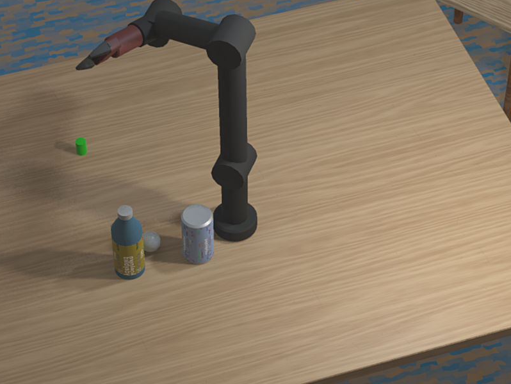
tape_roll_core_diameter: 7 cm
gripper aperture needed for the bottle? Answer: 6 cm, roughly.
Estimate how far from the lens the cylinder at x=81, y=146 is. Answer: Roughly 365 cm from the viewpoint.
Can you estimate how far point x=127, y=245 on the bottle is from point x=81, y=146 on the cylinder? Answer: Roughly 39 cm.
